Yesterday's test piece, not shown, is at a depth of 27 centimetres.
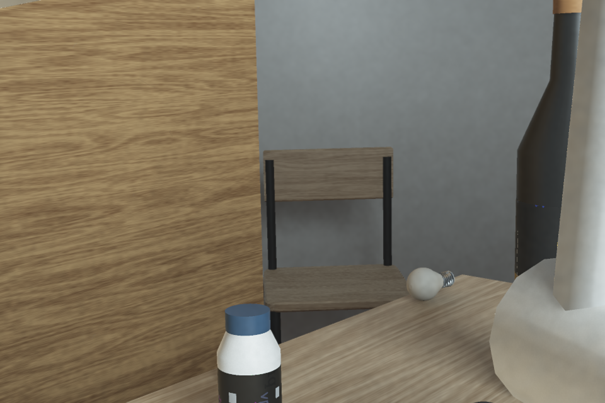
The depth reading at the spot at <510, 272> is 353 centimetres.
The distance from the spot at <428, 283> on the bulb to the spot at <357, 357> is 18 centimetres.
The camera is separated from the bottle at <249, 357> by 57 centimetres.
